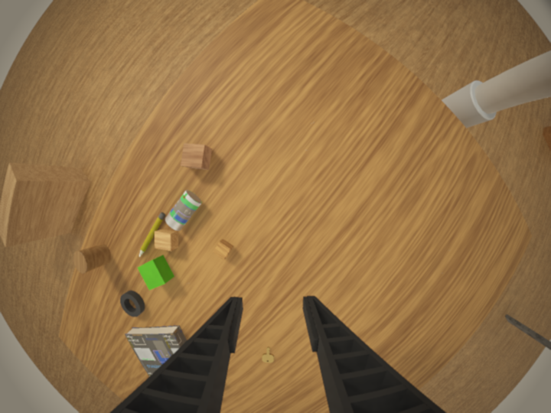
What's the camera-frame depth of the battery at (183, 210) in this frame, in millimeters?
Approx. 343 millimeters.

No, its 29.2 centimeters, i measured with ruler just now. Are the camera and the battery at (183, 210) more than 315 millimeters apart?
No.

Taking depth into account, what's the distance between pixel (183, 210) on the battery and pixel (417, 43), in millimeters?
Approx. 1534 millimeters.

